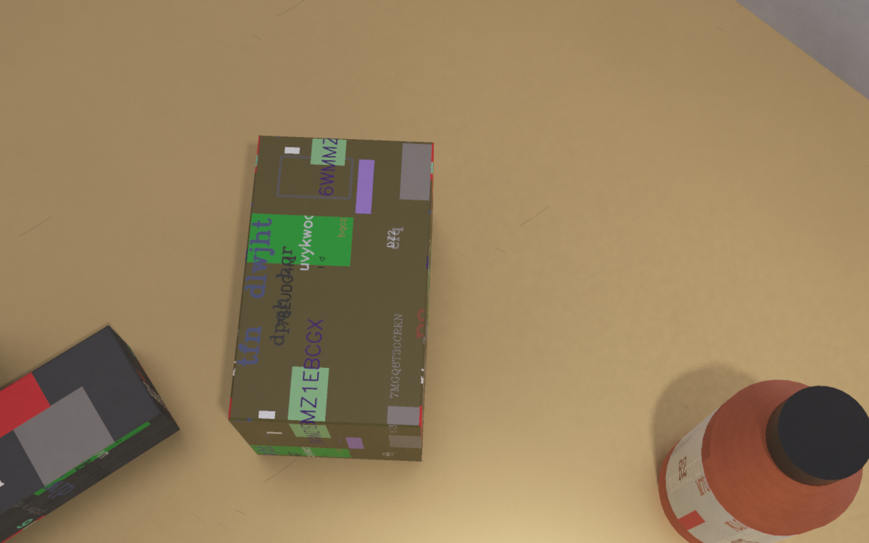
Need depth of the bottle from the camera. approximately 0.35 meters
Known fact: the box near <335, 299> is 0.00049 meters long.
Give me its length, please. About 0.13 meters, going by the photo. Is 0.00049 meters a typo?
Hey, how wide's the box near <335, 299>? approximately 0.07 meters
